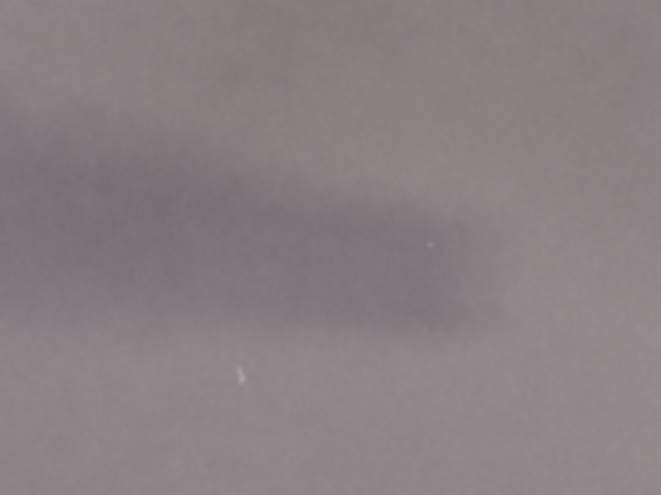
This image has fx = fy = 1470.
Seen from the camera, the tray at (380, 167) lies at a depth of 117 mm.
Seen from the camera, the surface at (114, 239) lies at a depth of 124 mm.
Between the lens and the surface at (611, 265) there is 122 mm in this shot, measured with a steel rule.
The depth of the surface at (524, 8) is 106 mm.
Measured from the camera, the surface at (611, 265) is 122 mm away.
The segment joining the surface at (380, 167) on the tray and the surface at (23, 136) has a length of 29 mm.
